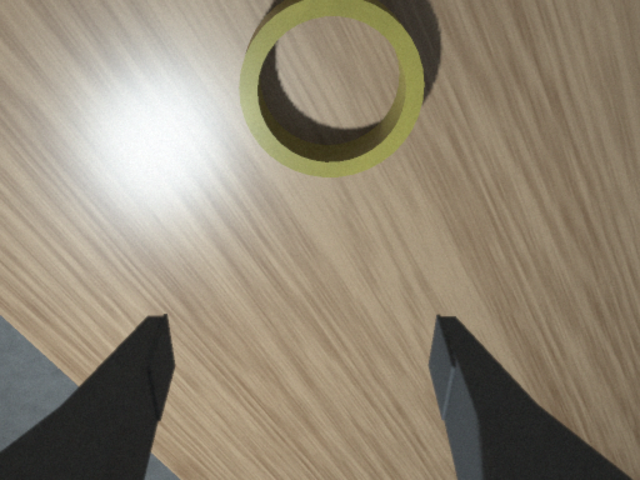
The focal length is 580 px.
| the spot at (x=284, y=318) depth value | 0.404 meters |
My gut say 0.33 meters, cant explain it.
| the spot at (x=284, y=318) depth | 0.404 meters |
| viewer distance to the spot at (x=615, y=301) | 0.405 meters |
